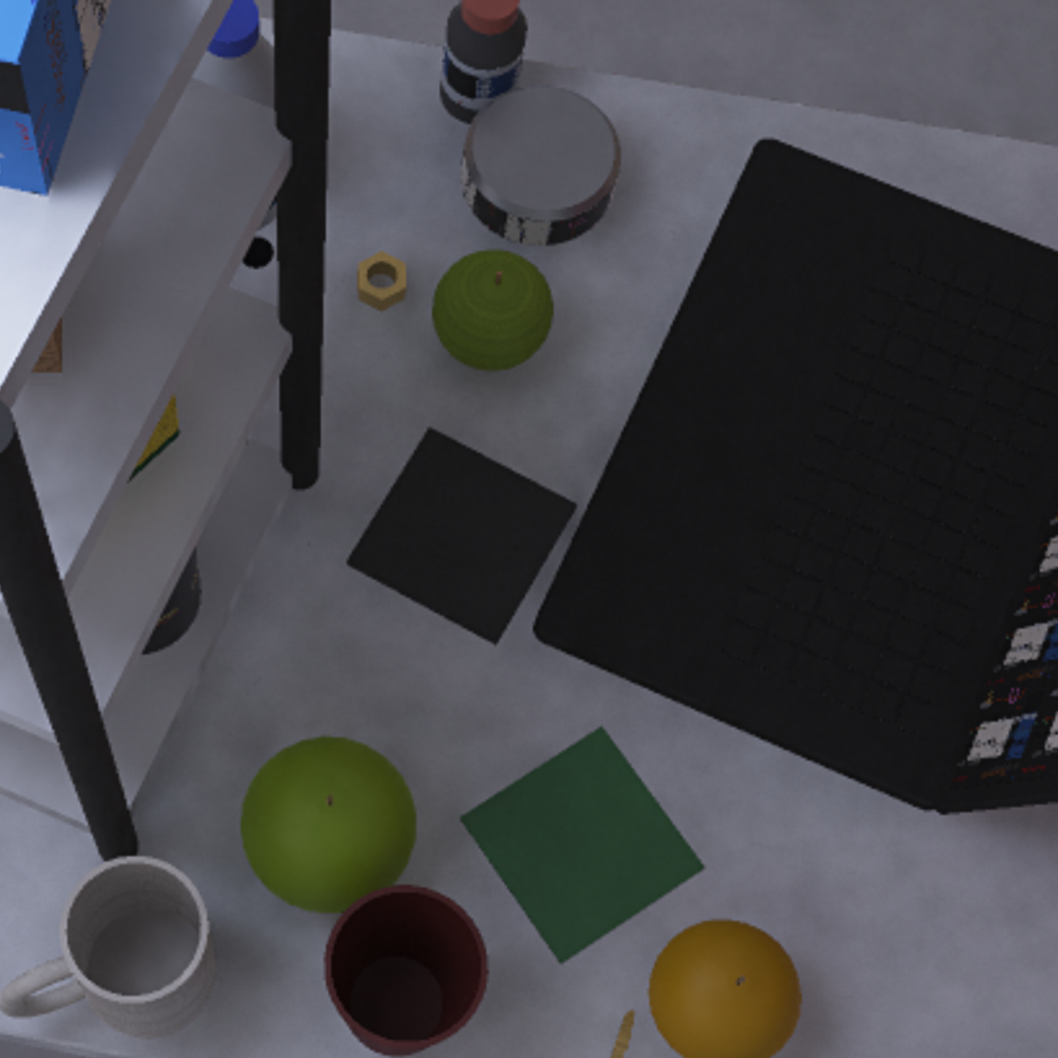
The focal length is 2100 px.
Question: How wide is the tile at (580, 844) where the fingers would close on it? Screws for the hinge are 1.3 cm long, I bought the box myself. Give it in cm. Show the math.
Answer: Depth ~ 103.8 cm
Edges: (511, 890), (650, 797)
Apparent size = sqrt((650 - 511)**2 + (890 - 797)**2) = 167 px
Physical size = depth * apparent size / focal length = 103.8 * 167 / 2100 = 8.3 cm
